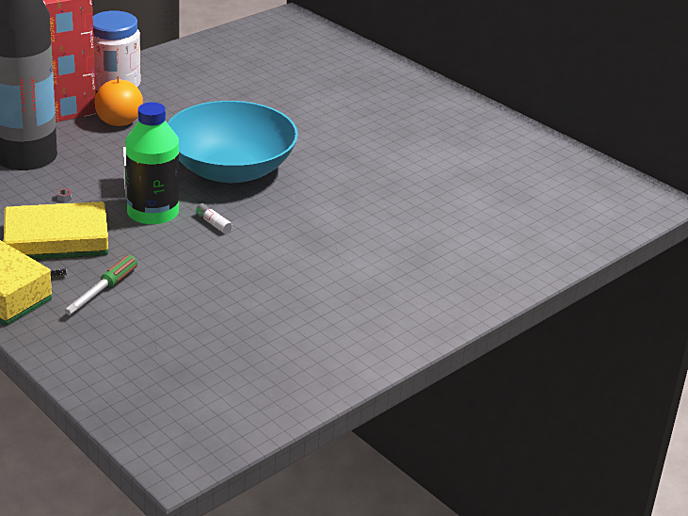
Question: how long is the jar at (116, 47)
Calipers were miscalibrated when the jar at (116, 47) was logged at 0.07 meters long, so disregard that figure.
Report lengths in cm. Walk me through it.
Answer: Distance from the camera ≈ 171.4 cm
Edge pixels: (115, 10), (118, 74)
Size in the image = √((118 − 115)² + (74 − 10)²) = 64 px
Focal length ≈ 1300 px
True size = distance from the camera × size in the image / focal length = 171.4 × 64 / 1300 = 8.4 cm
